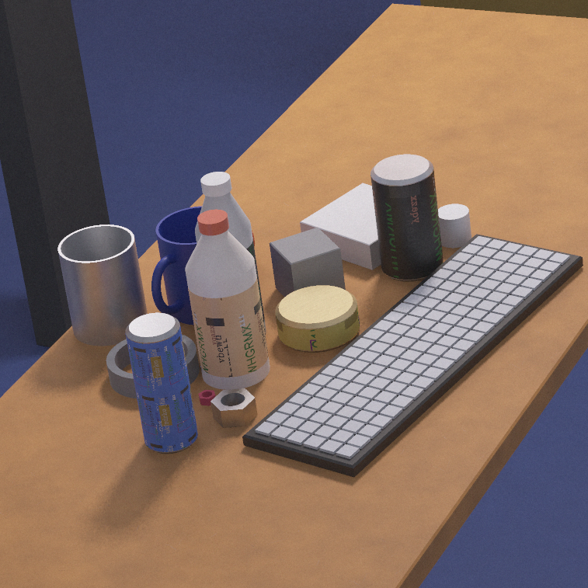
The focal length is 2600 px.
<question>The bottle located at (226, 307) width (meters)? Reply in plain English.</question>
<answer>Around 0.07 m across.</answer>
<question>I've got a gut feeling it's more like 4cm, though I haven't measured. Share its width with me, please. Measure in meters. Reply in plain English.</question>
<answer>That'd be about 0.07 m.</answer>
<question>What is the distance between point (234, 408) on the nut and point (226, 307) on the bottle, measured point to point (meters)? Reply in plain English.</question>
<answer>I'd say 0.1 m.</answer>
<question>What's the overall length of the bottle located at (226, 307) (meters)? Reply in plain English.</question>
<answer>It comes to about 0.19 m.</answer>
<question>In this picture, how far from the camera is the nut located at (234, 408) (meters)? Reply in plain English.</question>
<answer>Its depth is about 2.56 m.</answer>
